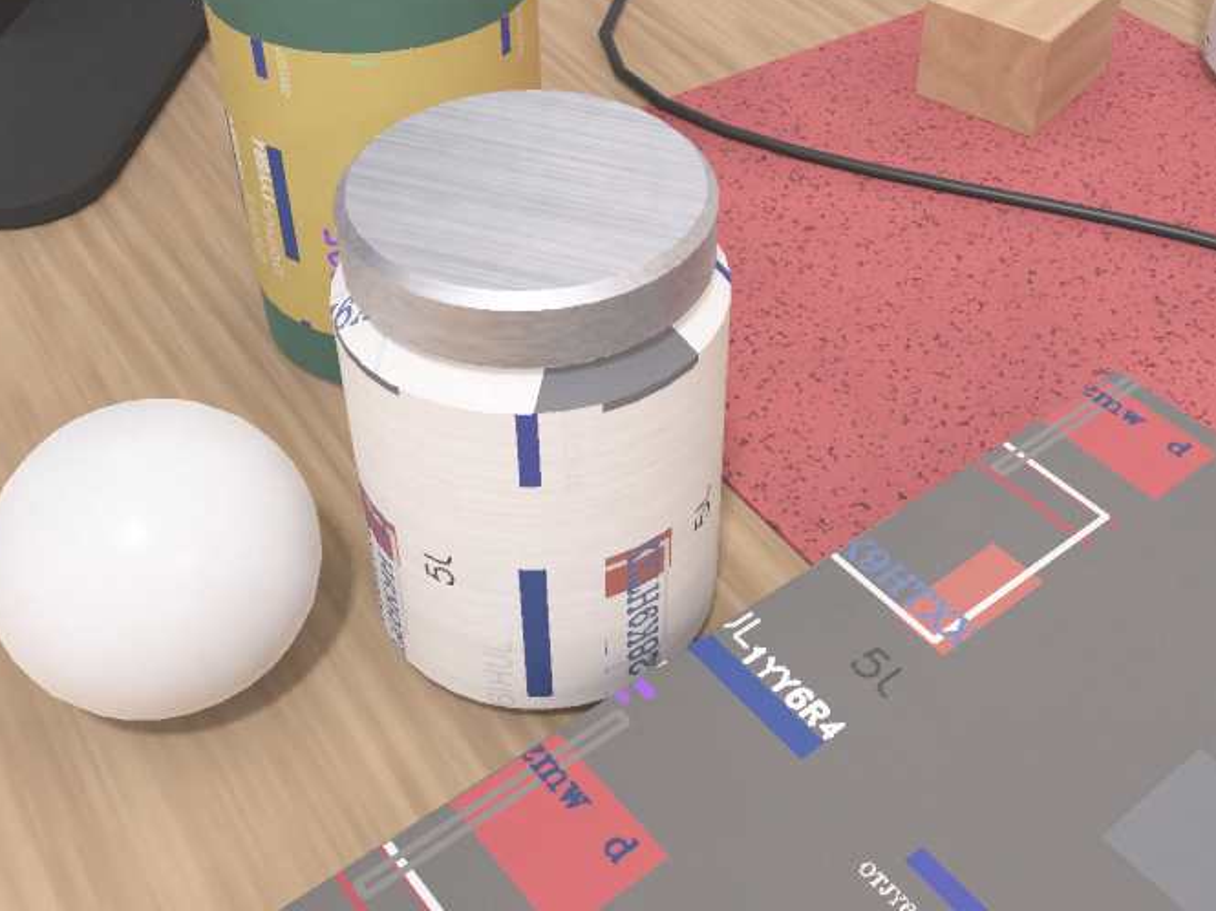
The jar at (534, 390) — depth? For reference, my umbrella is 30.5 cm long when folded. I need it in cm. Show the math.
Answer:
Physical size ≈ 6.3 cm
Edges: (345, 392), (725, 406)
Size in pixels = √((725 - 345)² + (406 - 392)²) = 380 px
Focal length ≈ 1510 px
Distance = focal length × physical size / size in pixels = 1510 × 6.3 / 380 = 25.0 cm
